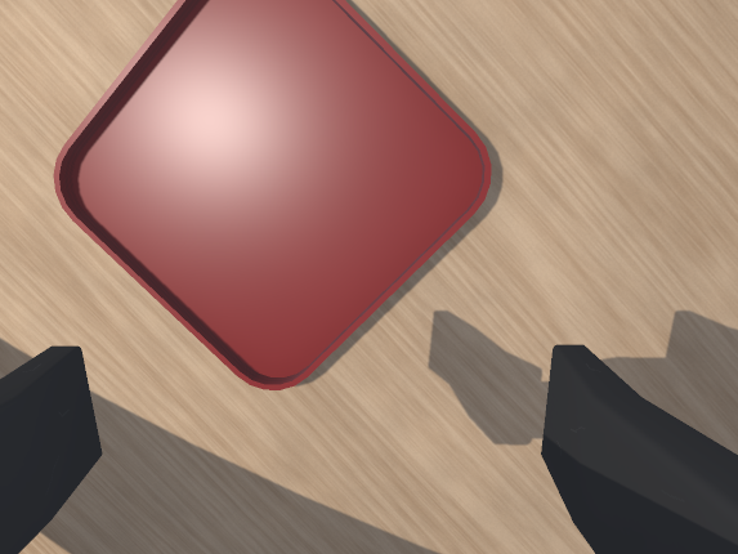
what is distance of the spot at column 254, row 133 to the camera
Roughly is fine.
21 centimeters.
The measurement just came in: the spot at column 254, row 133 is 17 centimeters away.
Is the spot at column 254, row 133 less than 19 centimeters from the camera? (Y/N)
Y.
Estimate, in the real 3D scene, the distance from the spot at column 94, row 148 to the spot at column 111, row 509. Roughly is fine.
13 centimeters.
